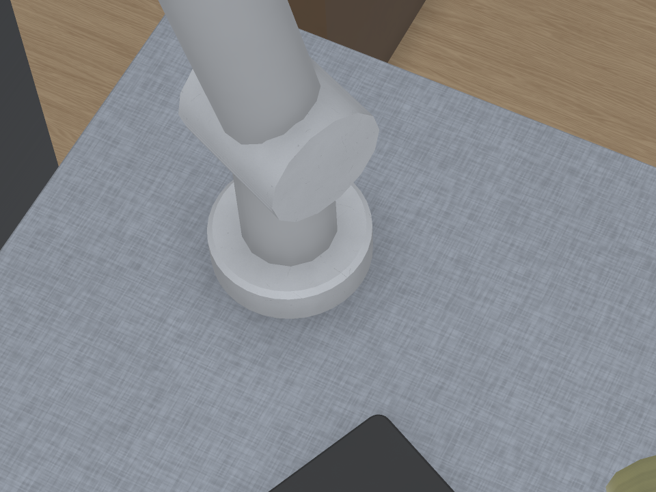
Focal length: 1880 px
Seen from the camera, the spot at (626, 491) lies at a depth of 710 millimetres.
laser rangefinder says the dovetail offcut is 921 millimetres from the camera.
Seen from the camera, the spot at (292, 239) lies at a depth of 1252 millimetres.
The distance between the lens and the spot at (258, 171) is 1152 millimetres.
